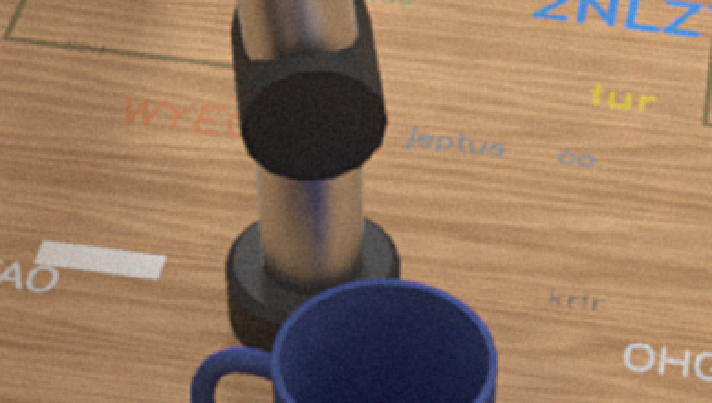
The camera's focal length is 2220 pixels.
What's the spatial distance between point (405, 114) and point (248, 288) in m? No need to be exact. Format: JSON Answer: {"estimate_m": 0.17}
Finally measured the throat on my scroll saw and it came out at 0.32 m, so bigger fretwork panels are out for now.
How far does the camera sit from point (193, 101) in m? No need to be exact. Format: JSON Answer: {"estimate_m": 1.09}
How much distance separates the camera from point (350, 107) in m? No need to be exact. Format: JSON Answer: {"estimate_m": 0.86}
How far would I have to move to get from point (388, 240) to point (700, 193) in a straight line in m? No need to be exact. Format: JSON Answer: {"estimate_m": 0.17}
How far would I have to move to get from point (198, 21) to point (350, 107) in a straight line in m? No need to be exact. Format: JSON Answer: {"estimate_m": 0.29}
